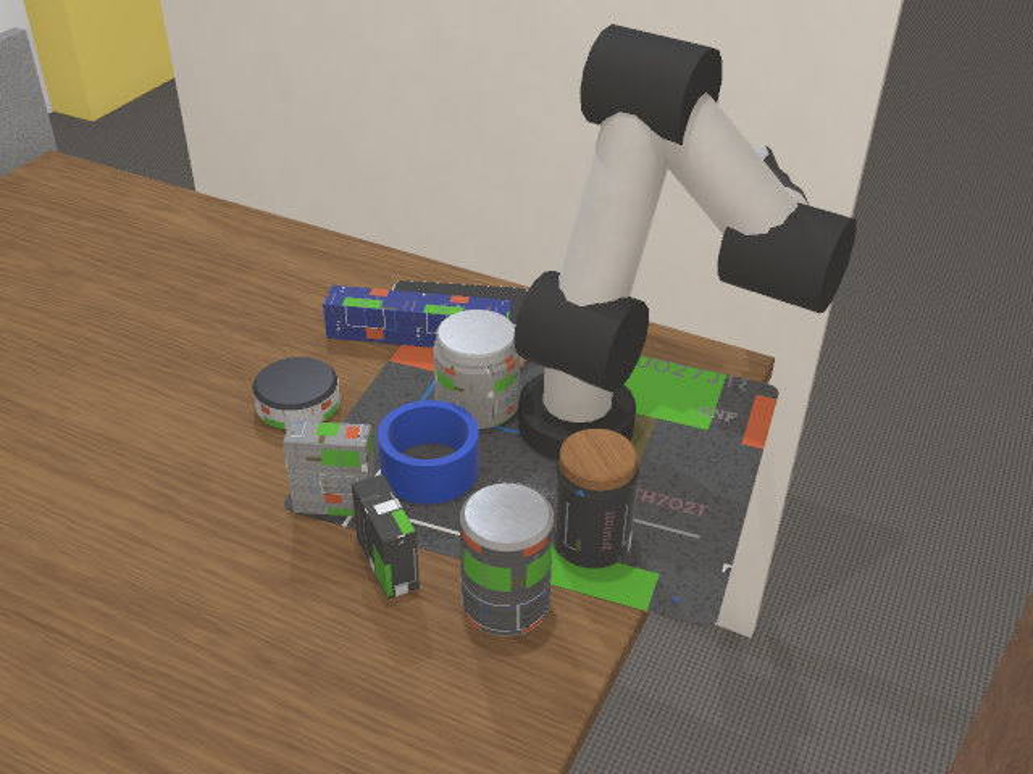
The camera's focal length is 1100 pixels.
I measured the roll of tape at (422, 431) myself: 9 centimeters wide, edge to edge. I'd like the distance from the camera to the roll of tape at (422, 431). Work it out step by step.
Real size = 9.0 cm (from the question)
Edges: (380, 452), (478, 452)
Apparent size = 478 − 380 = 98 px
Distance = focal length × real size ÷ apparent size = 1100 × 9.0 ÷ 98 = 101.0 cm
